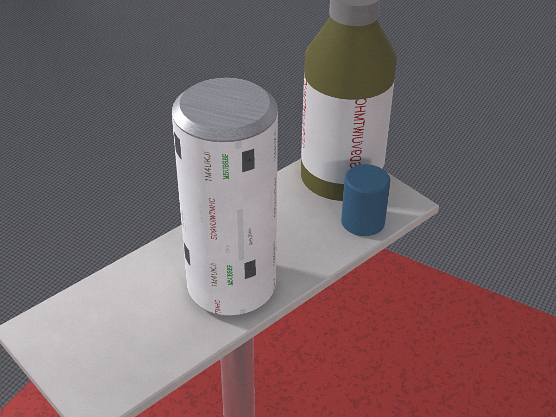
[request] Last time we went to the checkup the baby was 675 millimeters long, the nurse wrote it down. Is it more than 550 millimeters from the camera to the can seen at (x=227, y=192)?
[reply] Nope.
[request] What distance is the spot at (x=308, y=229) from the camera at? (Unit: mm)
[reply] ~547 millimeters.
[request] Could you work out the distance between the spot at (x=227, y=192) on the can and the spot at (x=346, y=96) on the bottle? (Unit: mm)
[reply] ~127 millimeters.
